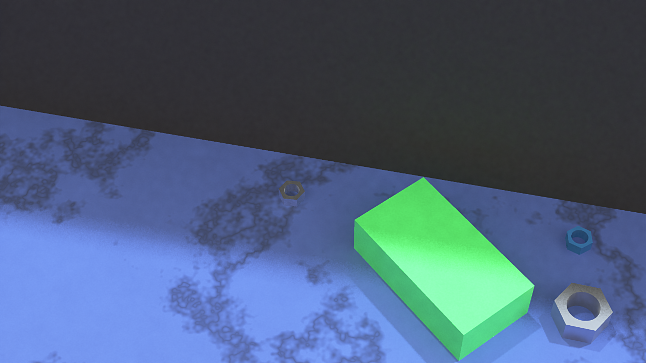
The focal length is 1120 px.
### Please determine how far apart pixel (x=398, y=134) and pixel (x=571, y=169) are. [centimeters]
7.1

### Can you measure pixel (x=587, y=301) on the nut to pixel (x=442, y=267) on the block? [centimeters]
5.9

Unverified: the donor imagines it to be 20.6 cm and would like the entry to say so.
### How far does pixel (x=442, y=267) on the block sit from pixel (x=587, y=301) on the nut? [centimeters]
5.9

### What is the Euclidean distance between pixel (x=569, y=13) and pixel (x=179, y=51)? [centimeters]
15.5

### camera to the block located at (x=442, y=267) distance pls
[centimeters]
42.8

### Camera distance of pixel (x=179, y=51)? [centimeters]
45.1

